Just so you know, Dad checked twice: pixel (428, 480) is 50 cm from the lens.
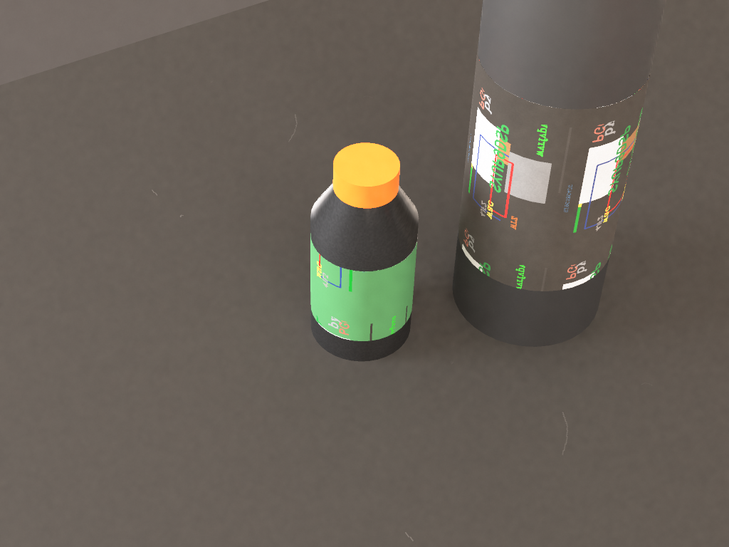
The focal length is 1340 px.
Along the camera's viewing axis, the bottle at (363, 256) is 50 cm out.
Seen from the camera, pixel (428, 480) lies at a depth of 50 cm.
